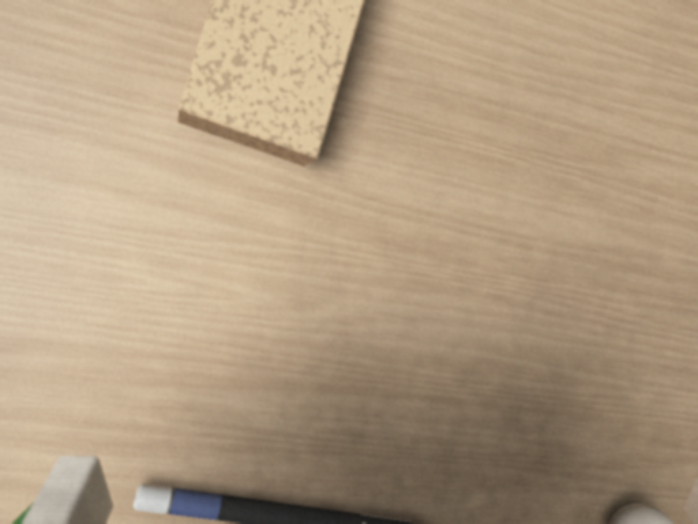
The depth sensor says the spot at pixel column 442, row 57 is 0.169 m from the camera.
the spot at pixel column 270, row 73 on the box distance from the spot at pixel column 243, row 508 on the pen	0.11 m
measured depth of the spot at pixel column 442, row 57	0.169 m
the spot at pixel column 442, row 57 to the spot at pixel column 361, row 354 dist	0.089 m
